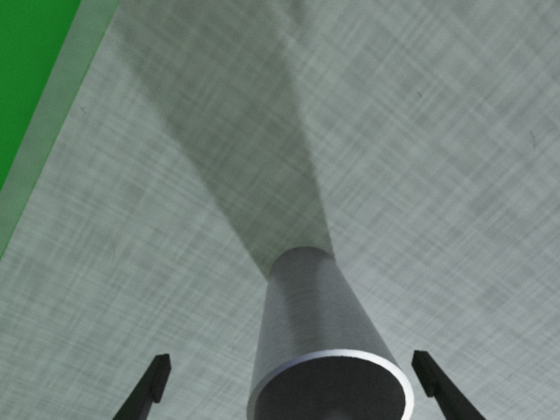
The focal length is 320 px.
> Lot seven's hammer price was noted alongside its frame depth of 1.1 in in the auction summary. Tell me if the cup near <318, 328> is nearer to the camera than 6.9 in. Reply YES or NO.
YES
